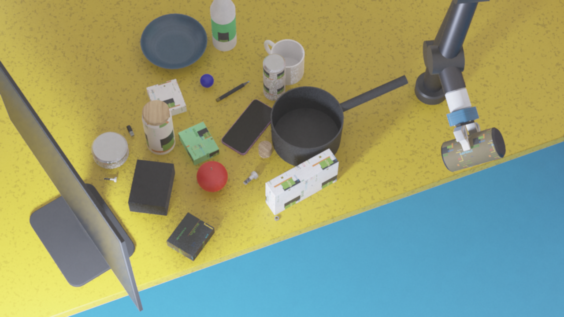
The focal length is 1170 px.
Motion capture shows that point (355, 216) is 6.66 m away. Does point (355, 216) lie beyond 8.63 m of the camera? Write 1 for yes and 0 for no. 0
